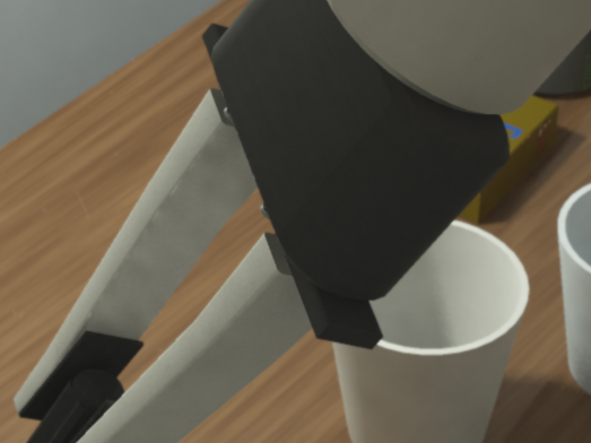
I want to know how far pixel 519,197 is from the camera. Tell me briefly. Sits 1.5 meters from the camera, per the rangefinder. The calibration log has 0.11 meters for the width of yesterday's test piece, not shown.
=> It's 1.5 meters.
